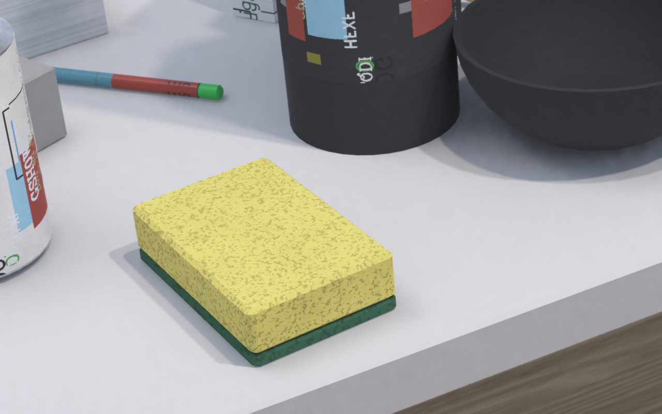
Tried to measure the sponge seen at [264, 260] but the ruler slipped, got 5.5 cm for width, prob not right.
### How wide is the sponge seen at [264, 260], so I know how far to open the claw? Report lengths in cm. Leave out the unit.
7.6

